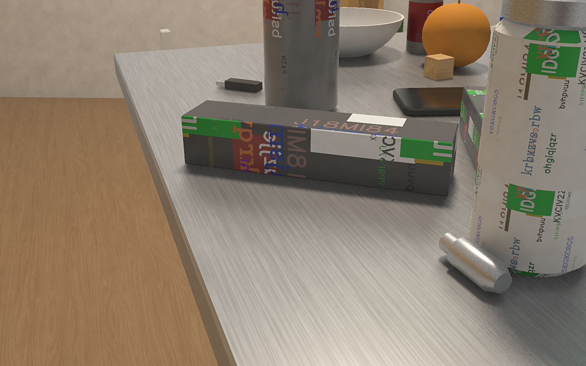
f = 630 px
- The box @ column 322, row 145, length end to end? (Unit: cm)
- 20.6 centimetres
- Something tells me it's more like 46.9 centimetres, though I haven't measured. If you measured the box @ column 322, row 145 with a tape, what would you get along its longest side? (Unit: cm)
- 20.6 centimetres
